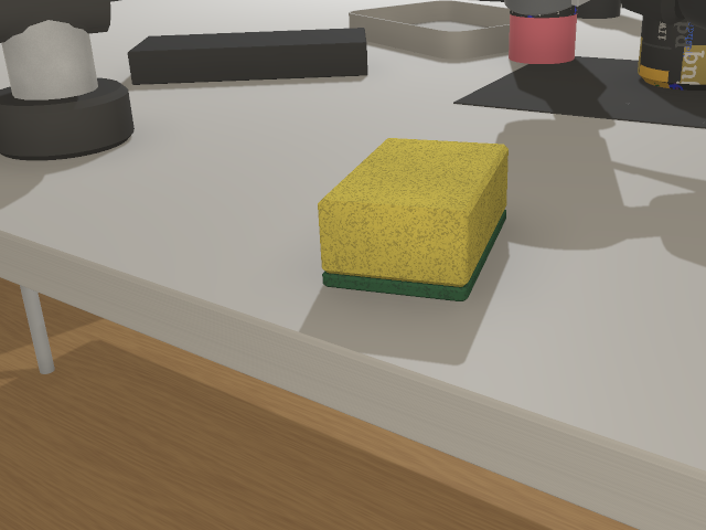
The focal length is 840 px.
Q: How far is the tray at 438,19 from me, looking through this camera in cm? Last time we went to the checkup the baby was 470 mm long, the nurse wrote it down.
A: 99.3 centimeters
